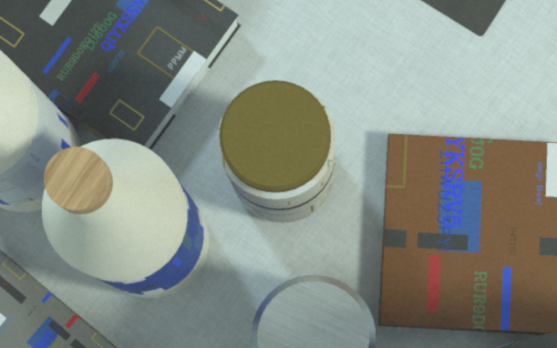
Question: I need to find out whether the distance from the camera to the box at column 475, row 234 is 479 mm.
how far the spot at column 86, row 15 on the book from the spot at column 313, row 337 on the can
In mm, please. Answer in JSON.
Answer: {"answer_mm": 275}

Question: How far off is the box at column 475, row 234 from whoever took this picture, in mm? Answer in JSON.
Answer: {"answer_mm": 980}

